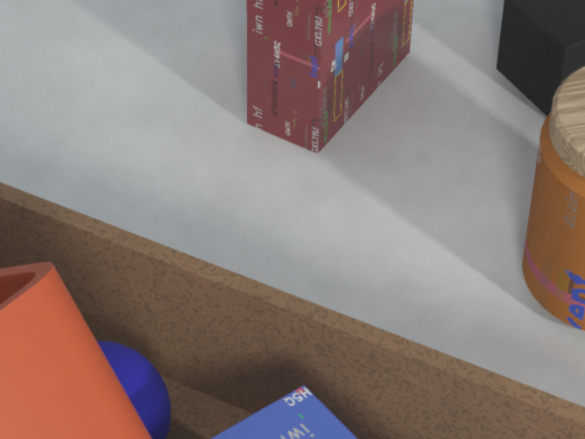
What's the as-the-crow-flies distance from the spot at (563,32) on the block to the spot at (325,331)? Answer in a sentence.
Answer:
My estimate is 24.3 cm.
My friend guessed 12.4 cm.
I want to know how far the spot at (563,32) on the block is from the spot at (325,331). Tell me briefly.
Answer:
Roughly 24.3 cm in a straight line.
